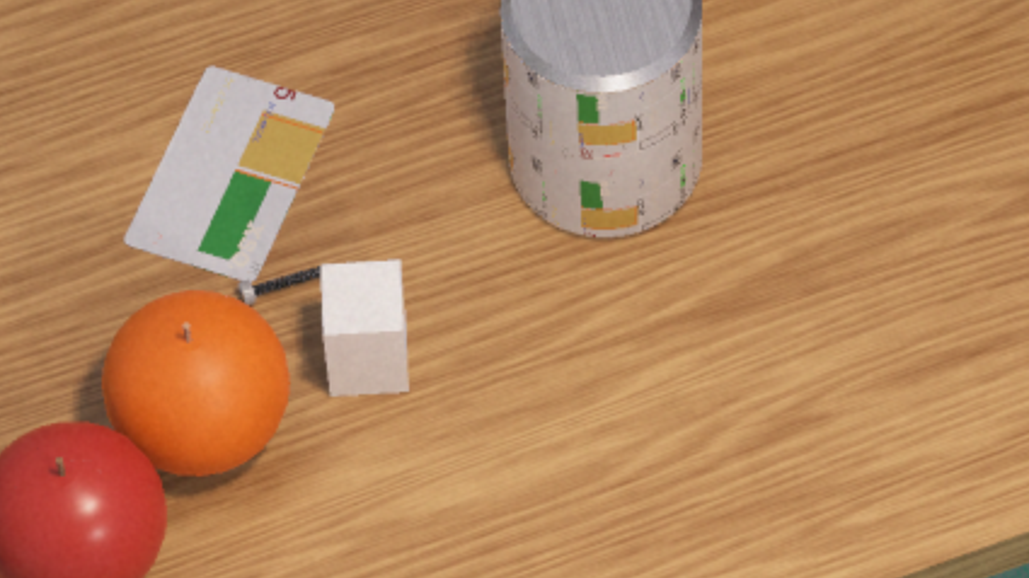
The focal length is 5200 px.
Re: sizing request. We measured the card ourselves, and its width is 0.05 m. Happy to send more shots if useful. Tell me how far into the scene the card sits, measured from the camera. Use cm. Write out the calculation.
Physical size ≈ 5.0 cm (from the question)
Endpoints: (170, 146), (290, 202)
Size in the image = √((290 − 170)² + (202 − 146)²) = 132 px
Depth = focal length × physical size ÷ size in the image = 5200 × 5.0 ÷ 132 = 197.0 cm
